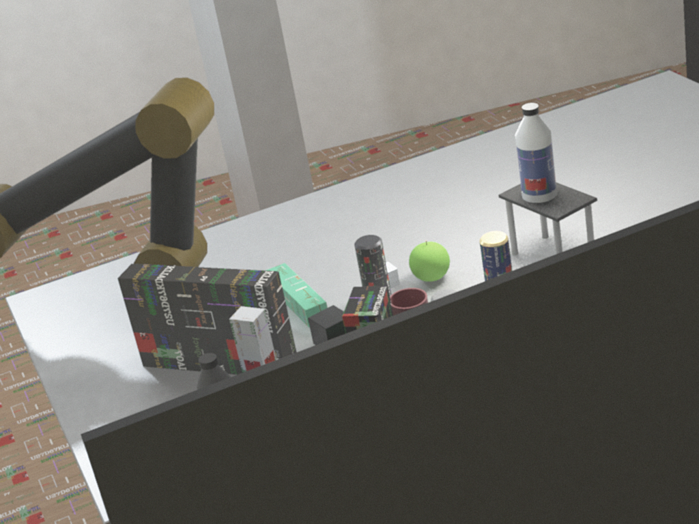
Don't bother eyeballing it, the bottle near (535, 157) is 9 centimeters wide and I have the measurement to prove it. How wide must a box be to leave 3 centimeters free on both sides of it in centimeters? 15
